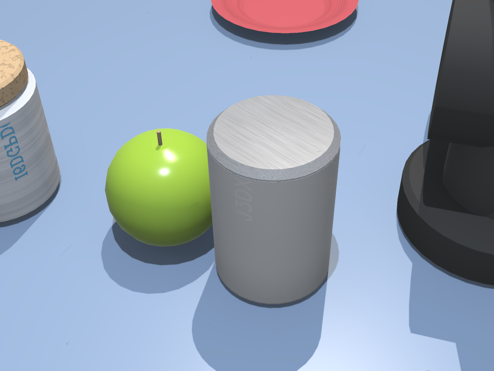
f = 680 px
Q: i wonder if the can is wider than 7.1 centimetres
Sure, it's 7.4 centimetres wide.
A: Yep
